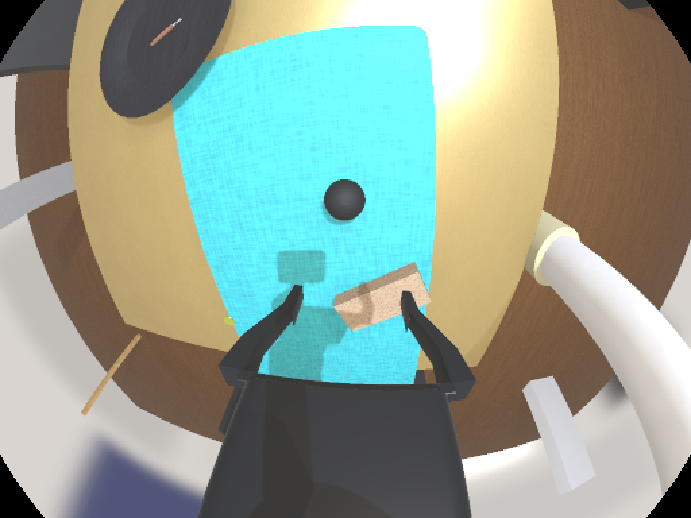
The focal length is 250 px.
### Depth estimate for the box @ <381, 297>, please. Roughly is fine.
11 inches.

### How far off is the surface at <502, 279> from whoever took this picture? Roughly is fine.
11 inches.

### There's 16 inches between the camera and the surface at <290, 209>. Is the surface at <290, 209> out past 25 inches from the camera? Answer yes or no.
No.

